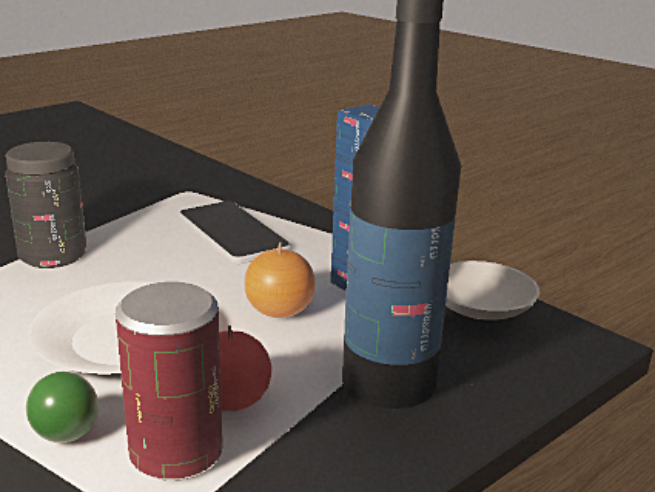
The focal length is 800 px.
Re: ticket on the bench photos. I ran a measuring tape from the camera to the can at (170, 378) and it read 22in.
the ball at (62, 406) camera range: 24in
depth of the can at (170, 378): 22in
